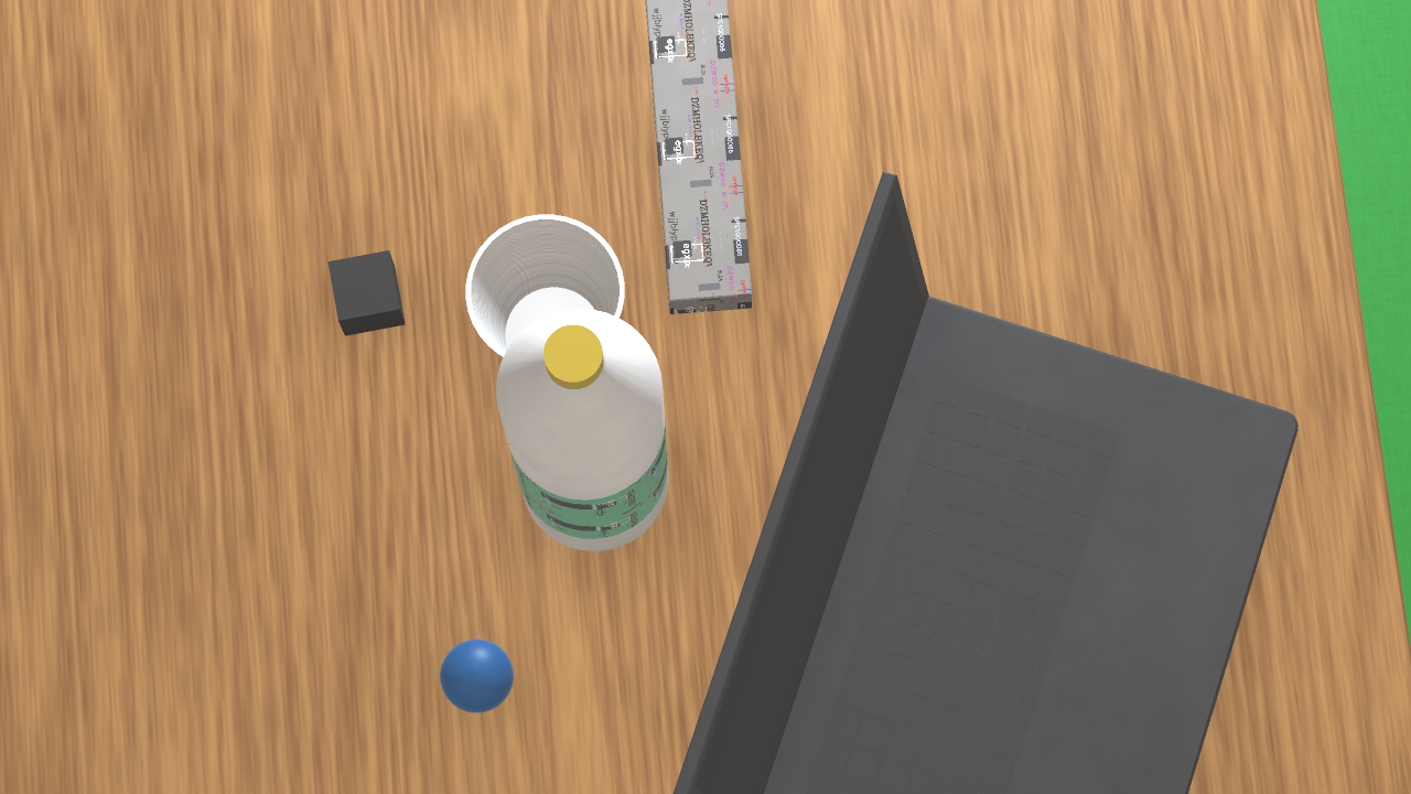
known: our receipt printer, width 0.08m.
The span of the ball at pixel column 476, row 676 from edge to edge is 0.04m.
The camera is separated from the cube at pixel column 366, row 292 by 1.96m.
